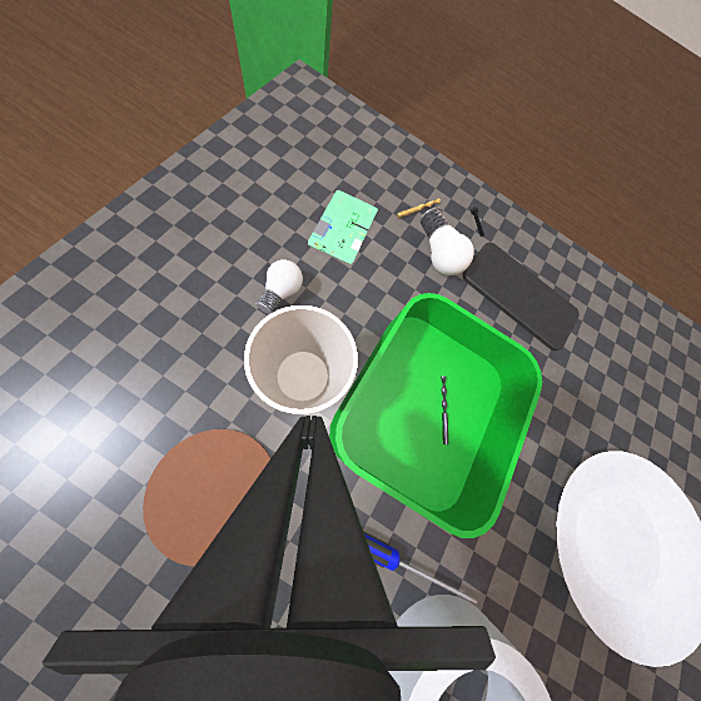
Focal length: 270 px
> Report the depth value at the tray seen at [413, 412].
0.26 m
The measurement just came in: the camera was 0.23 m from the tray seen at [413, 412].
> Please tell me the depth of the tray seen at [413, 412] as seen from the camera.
0.23 m
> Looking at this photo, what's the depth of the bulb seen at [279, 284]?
0.216 m
